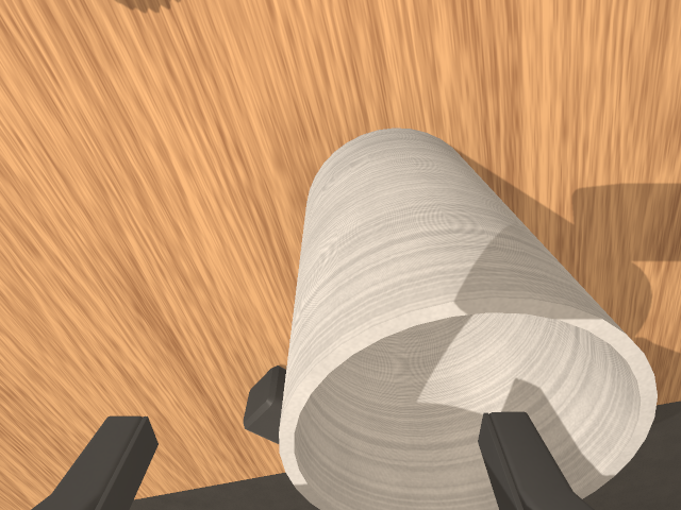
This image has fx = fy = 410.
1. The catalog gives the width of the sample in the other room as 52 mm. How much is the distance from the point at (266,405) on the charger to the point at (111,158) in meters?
0.132 m
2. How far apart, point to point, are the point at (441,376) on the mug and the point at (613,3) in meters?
0.143 m
